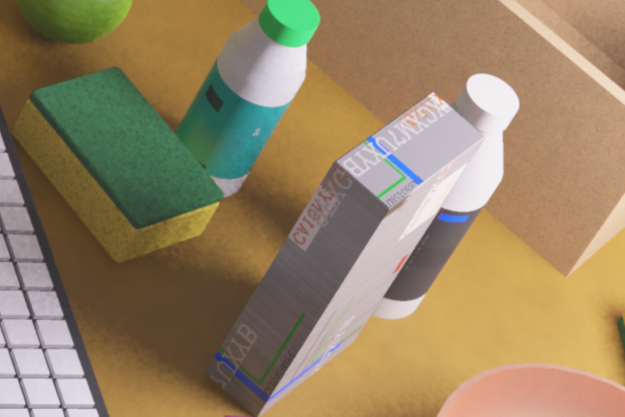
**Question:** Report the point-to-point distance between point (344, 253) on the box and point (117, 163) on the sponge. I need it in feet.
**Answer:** 0.6 feet

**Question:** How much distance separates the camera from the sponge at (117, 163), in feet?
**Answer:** 5.9 feet

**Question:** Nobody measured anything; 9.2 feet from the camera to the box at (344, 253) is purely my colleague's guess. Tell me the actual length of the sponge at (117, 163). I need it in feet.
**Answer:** 0.4 feet

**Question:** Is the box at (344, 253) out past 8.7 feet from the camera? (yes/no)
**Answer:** No

